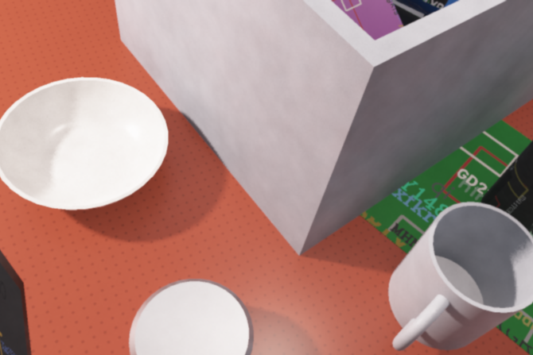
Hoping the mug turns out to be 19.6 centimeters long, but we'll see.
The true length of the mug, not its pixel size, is 12 centimeters.
